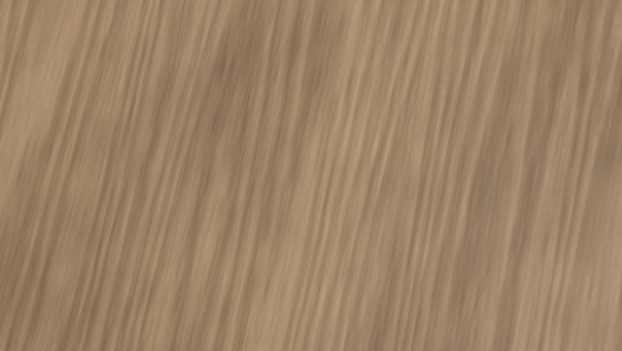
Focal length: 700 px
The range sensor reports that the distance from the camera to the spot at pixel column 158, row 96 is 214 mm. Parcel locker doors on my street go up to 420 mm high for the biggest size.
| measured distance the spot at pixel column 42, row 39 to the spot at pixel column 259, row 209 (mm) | 92 |
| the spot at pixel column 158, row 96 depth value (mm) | 214 |
